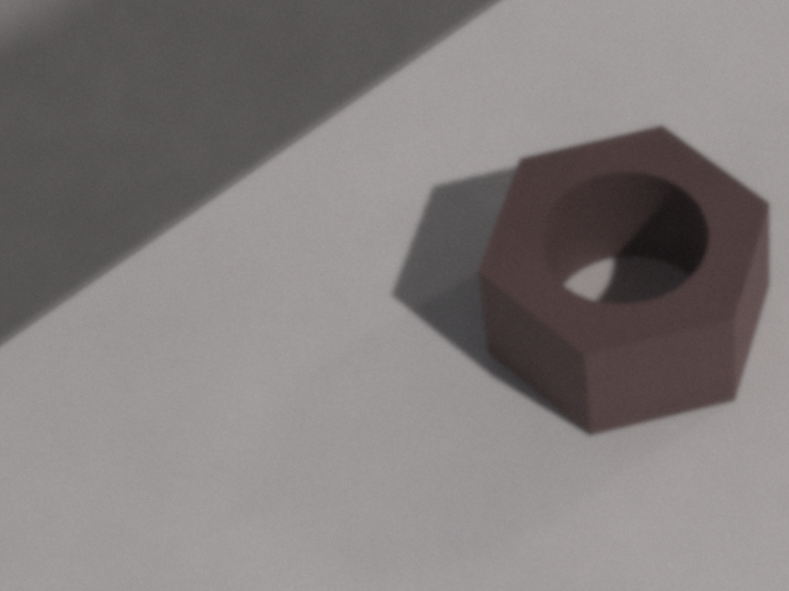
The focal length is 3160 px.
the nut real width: 4.3 centimeters
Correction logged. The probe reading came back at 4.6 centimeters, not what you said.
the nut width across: 4.6 centimeters
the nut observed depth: 50.8 centimeters
